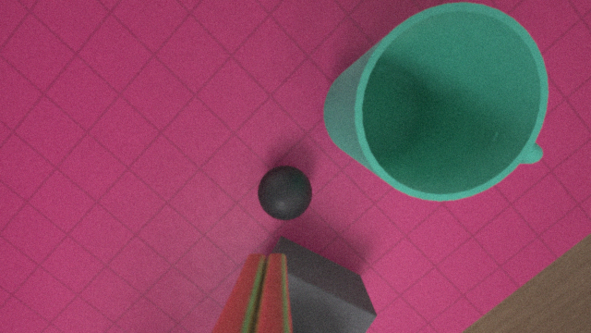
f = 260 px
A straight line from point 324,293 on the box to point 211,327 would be 13.7 cm long.
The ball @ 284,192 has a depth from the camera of 18.6 cm.
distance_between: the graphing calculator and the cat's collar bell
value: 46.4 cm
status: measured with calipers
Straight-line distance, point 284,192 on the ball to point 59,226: 21 cm.
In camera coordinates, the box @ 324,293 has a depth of 19.1 cm.
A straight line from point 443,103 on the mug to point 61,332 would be 39 cm long.
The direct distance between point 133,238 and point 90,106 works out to 11.7 cm.
